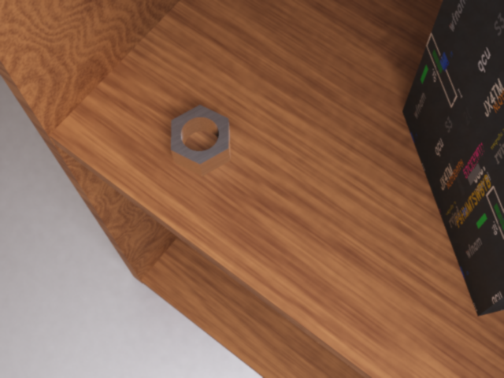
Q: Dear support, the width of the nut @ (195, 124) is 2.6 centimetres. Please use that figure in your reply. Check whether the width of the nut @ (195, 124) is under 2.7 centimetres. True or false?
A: true
